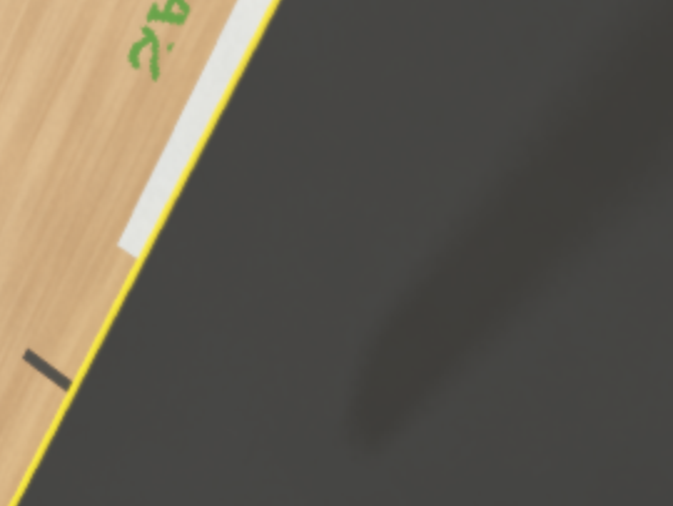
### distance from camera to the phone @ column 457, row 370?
approximately 3.9 inches

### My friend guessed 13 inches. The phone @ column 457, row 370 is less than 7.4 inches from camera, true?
yes

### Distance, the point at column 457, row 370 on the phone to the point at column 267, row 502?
approximately 1 inch

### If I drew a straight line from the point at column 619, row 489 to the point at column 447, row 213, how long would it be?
approximately 1.2 inches

